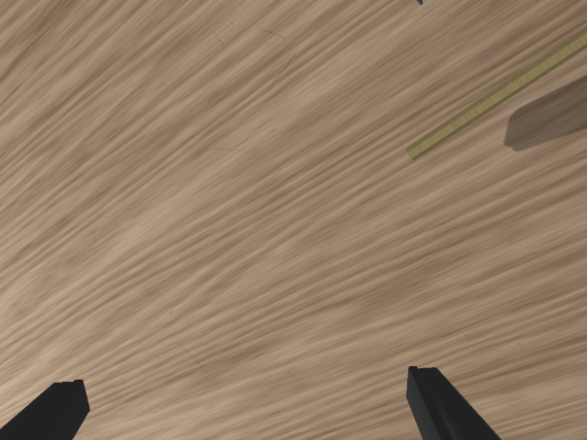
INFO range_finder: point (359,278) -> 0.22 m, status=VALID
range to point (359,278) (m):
0.22
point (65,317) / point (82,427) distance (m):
0.095
